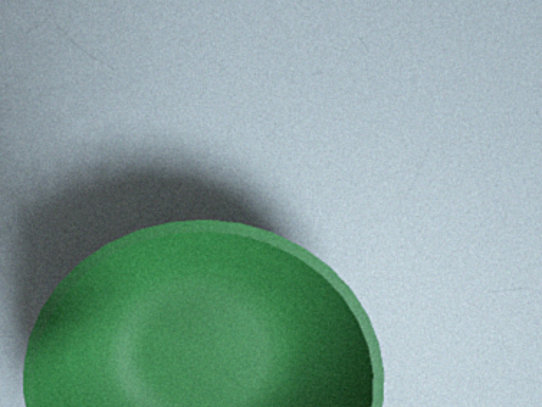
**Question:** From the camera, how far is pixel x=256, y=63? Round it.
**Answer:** about 14 cm

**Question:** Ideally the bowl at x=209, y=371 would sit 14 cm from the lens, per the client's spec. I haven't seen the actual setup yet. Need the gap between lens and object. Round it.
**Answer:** about 15 cm

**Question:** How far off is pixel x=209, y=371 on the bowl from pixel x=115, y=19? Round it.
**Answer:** about 11 cm

